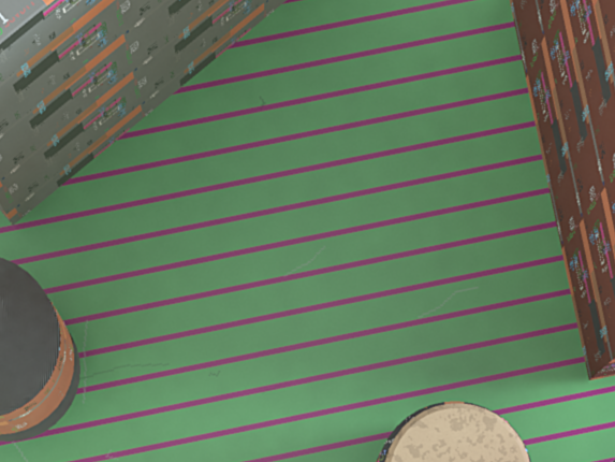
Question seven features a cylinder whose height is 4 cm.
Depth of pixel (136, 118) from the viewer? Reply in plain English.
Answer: The depth of pixel (136, 118) is 120.4 cm.
